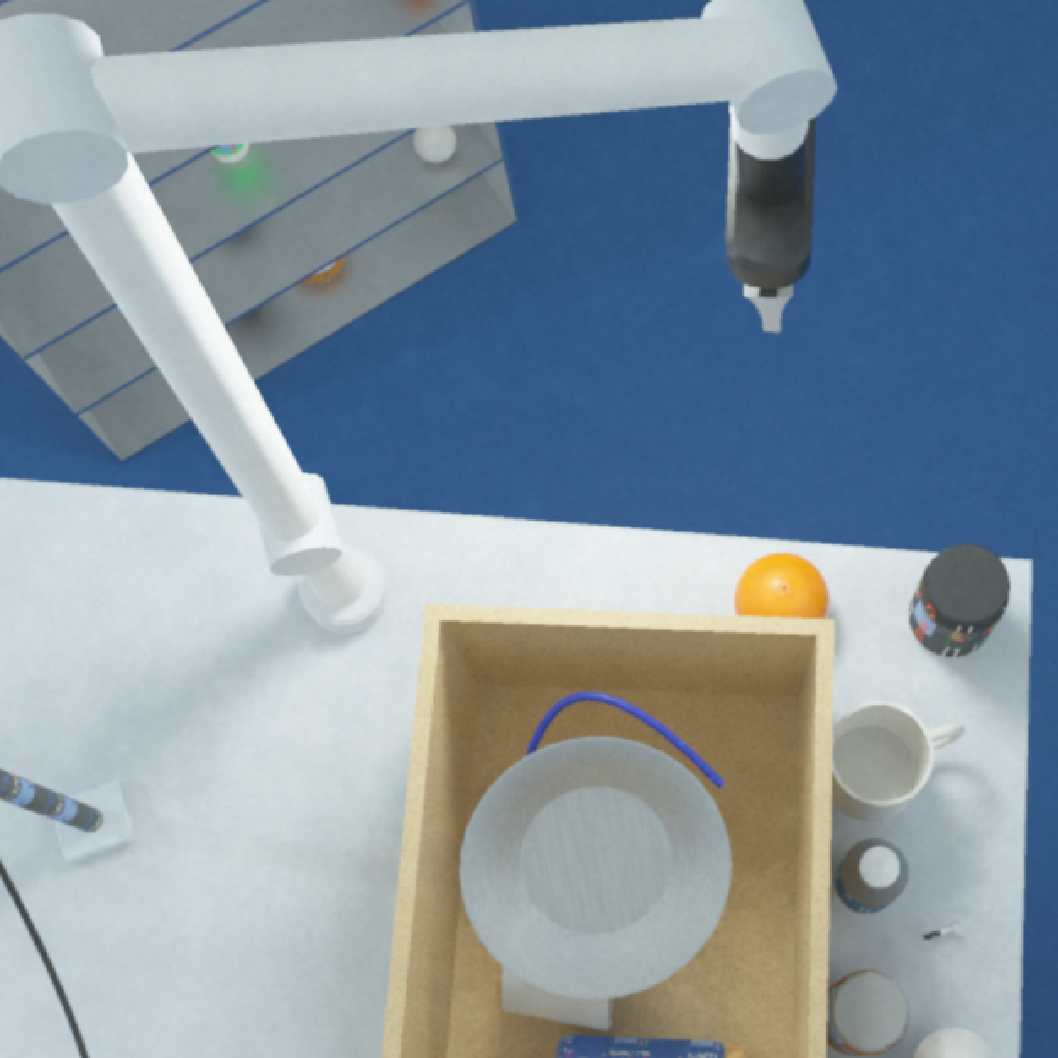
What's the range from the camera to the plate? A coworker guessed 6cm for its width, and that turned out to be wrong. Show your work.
Actual size ≈ 19.7 cm
Opposite edges: (460, 867), (730, 867)
Apparent size = 730 - 460 = 270 px
Focal length ≈ 1670 px
Depth = focal length · actual size / apparent size = 1670 · 19.7 / 270 = 121.8 cm
